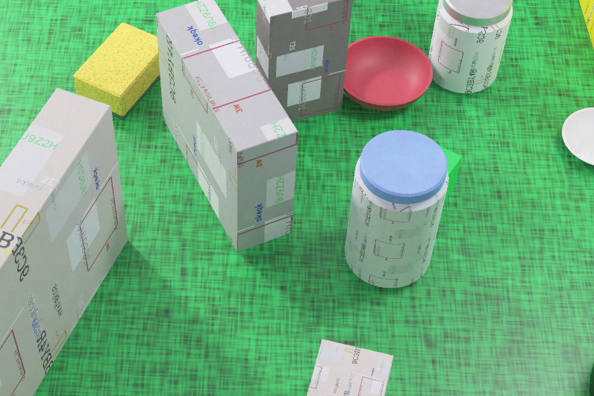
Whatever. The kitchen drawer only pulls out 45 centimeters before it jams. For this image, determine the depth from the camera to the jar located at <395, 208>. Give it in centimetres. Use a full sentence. Measured from the camera, the jar located at <395, 208> is 108 centimeters away.
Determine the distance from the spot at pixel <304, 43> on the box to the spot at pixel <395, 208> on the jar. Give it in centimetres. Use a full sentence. The spot at pixel <304, 43> on the box and the spot at pixel <395, 208> on the jar are 24.2 centimeters apart.
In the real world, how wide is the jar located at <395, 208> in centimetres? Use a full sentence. The span of the jar located at <395, 208> from edge to edge is 8.5 centimeters.
